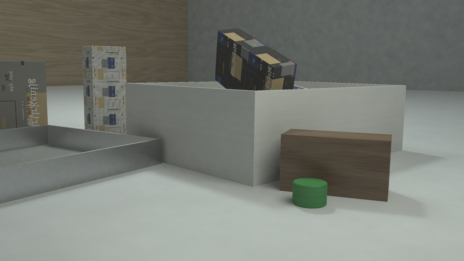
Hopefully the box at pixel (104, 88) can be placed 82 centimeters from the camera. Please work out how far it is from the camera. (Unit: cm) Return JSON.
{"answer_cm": 93.4}
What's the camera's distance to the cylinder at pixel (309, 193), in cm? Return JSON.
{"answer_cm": 48.6}
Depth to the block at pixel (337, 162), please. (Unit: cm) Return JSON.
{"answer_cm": 53}
